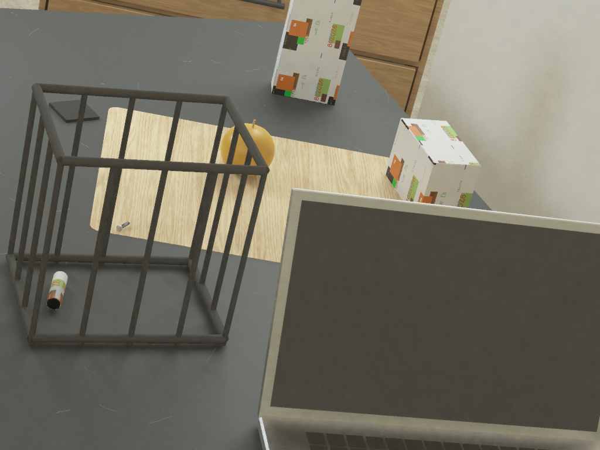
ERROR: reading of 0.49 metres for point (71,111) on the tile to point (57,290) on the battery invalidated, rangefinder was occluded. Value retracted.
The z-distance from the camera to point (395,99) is 2.97 metres.
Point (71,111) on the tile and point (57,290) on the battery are 0.41 metres apart.
